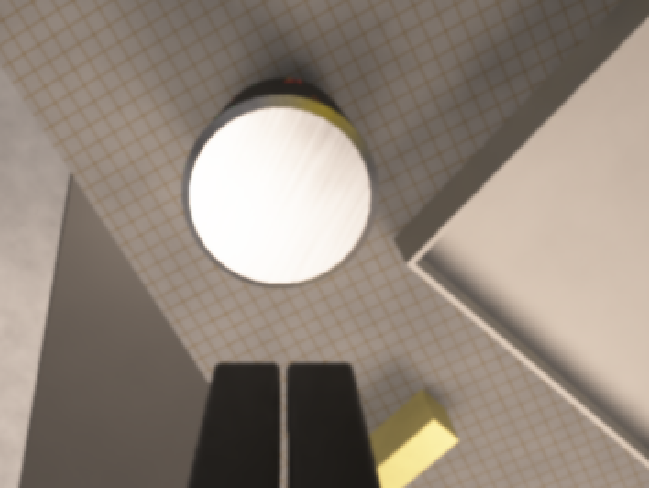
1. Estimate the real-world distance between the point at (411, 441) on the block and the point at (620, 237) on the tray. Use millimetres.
163 mm
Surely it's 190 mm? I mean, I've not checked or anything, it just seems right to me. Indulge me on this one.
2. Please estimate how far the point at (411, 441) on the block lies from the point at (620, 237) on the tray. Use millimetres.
163 mm
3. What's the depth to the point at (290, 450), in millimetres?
88 mm
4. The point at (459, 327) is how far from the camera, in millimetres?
366 mm
